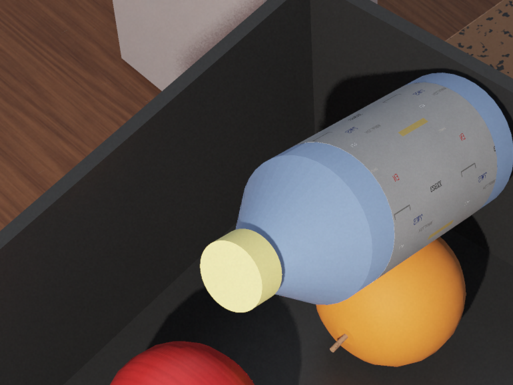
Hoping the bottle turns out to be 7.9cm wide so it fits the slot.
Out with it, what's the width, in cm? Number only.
6.3
